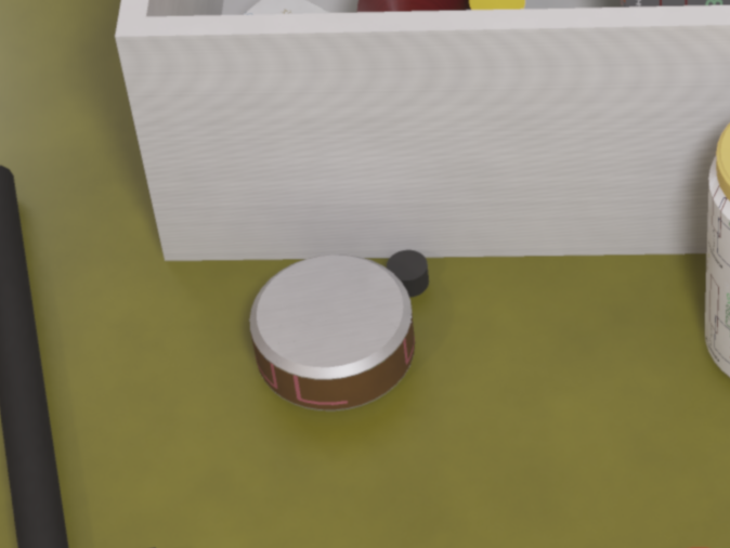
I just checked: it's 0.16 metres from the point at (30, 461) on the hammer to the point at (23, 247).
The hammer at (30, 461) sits 1.3 metres from the camera.
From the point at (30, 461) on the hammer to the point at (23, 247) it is 0.16 metres.
